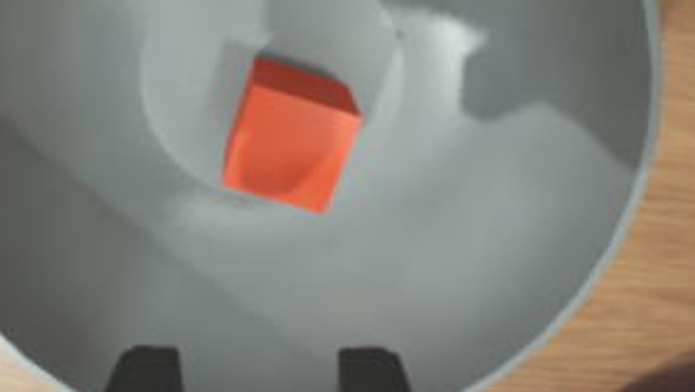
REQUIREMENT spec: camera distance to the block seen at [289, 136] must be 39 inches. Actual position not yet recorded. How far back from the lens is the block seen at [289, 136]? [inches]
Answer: 6.1
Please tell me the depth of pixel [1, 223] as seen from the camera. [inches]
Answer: 6.1
